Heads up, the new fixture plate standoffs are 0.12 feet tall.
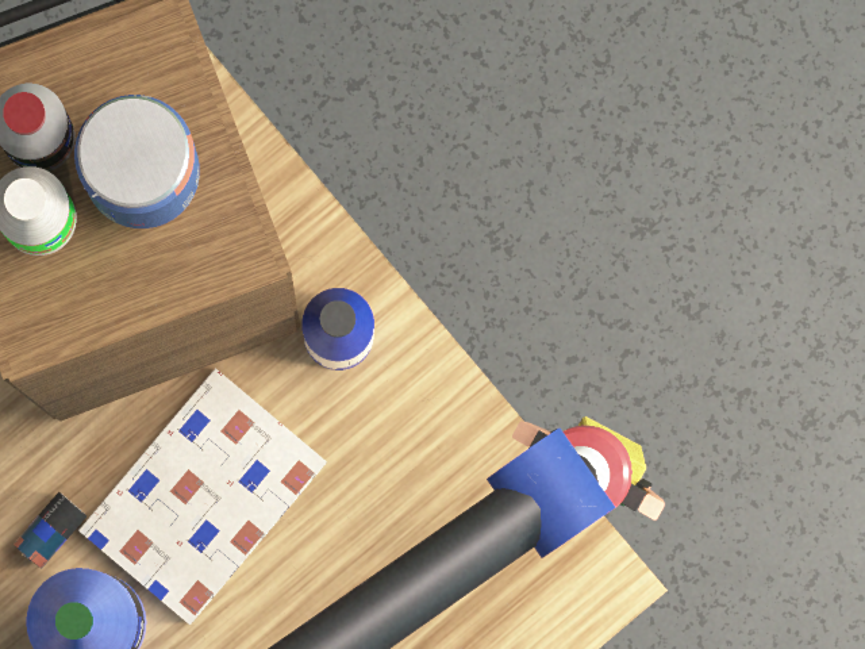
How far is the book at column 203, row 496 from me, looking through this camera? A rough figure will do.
Relative to the camera, the book at column 203, row 496 sits at a depth of 13 feet.
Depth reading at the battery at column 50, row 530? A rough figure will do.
The battery at column 50, row 530 is at a depth of 13 feet.
